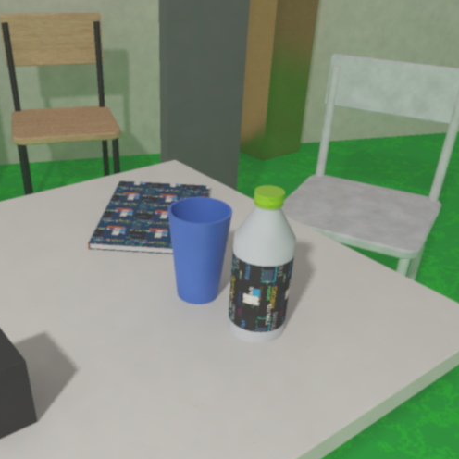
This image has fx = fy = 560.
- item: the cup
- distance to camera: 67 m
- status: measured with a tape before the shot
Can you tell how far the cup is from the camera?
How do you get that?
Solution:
67 m can't be right, so I'll go by the picture.
True size ≈ 12.9 cm
Edges: (200, 197), (200, 303)
Apparent size = 303 - 197 = 106 px
Distance = focal length · true size / apparent size = 560 · 12.9 / 106 = 68.2 cm
